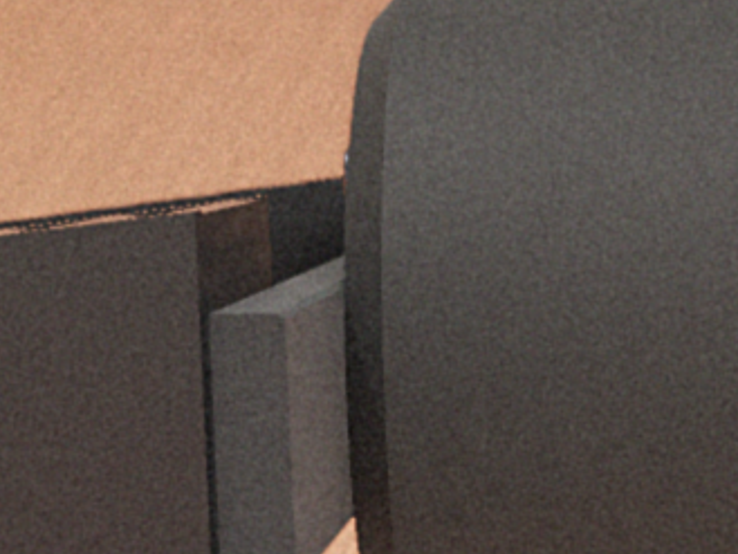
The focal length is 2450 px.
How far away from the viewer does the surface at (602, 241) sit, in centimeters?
Around 20.2 cm
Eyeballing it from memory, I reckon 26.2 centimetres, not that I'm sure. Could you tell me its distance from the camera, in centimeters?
Around 20.2 cm
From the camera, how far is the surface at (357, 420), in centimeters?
Around 20.6 cm
